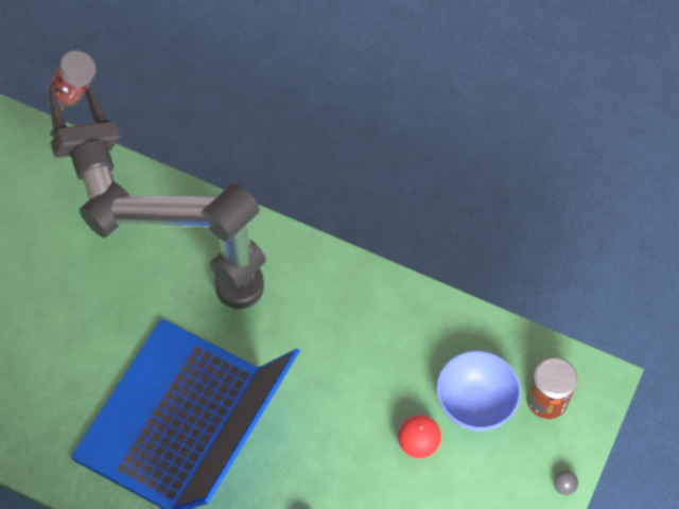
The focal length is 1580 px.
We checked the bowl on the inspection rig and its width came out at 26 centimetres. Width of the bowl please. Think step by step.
Physical span = 26.0 cm (given)
So the width is 26.0 cm.
